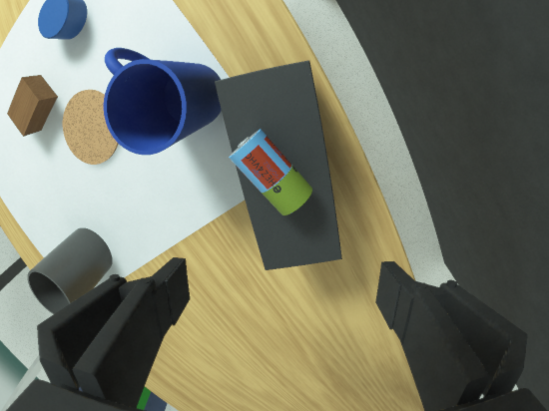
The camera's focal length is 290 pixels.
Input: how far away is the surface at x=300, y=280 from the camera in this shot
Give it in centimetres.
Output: 34.9
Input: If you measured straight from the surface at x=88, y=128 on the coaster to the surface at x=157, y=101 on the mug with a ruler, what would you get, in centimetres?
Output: 10.8
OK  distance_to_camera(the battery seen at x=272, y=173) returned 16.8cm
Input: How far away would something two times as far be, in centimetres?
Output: 33.6
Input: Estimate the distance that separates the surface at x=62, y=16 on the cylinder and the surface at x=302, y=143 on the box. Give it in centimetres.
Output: 28.1
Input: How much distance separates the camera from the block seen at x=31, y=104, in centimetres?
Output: 24.1
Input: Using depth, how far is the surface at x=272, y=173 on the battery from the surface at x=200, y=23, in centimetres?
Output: 18.2
